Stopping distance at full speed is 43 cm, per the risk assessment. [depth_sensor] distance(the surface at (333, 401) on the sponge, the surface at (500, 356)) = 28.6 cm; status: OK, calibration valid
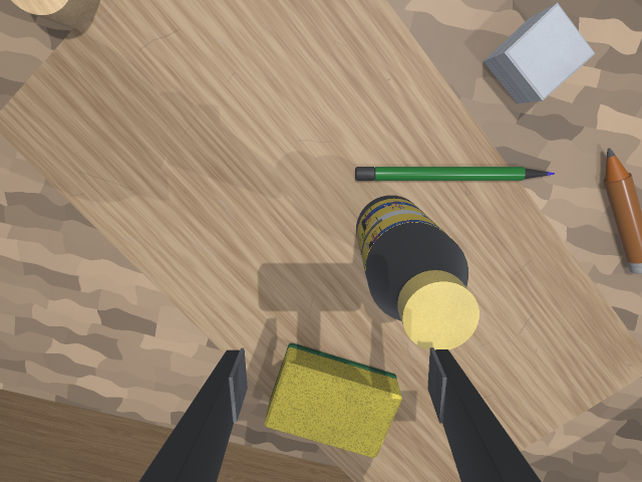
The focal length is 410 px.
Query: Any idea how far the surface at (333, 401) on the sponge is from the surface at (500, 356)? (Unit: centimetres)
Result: 28.6
